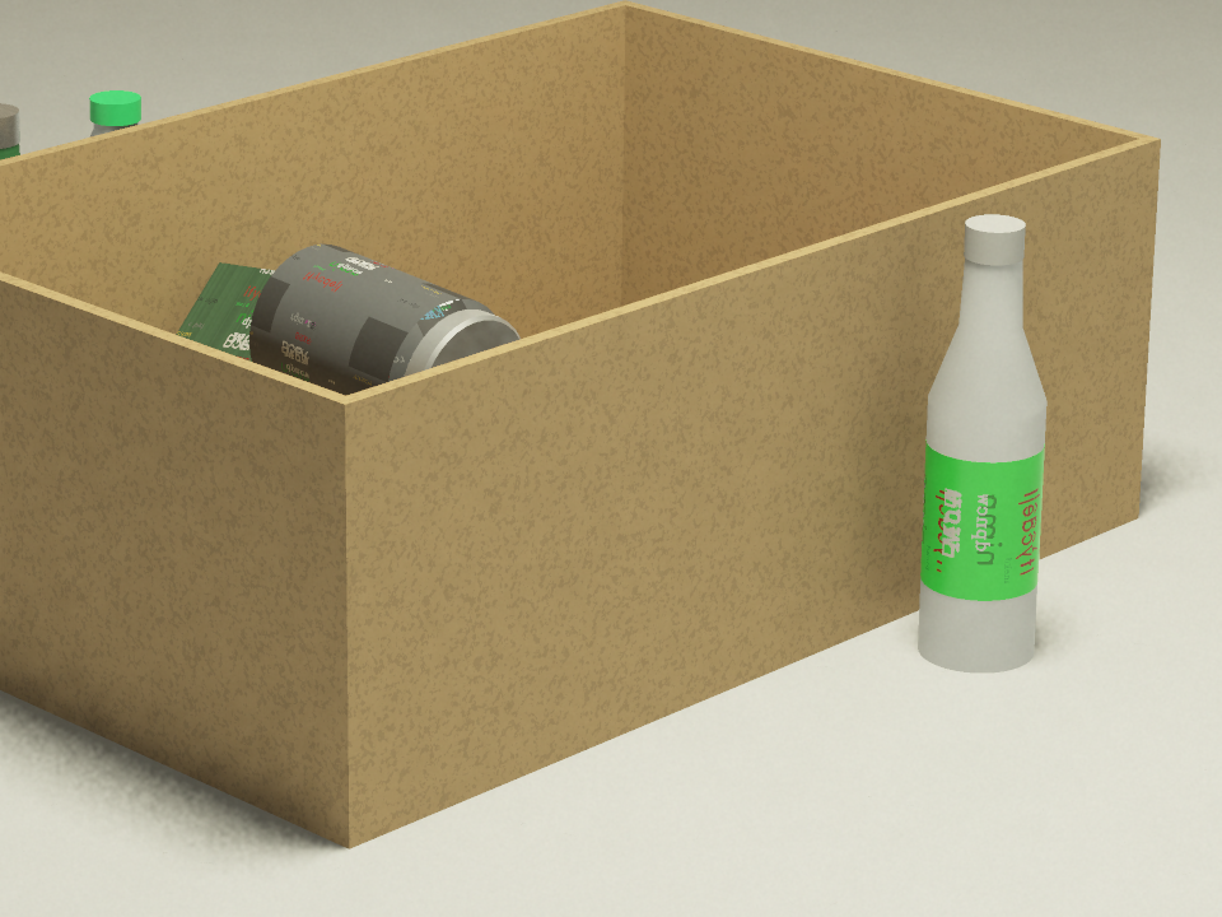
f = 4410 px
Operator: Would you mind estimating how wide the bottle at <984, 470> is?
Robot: ~0.06 m
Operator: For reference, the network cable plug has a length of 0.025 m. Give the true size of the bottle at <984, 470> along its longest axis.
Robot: ~0.24 m
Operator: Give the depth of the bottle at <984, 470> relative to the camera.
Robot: ~2.21 m
